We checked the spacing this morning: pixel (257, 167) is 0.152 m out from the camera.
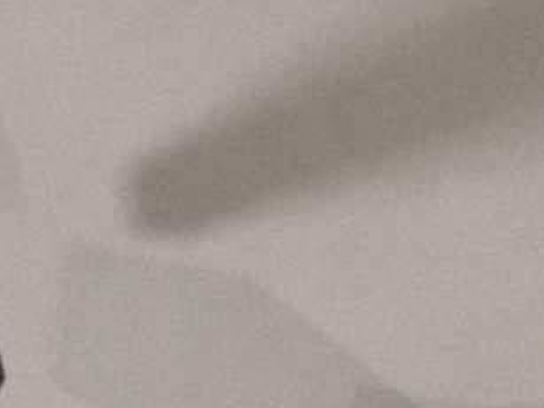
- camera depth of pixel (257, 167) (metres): 0.152
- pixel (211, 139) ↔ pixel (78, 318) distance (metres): 0.05
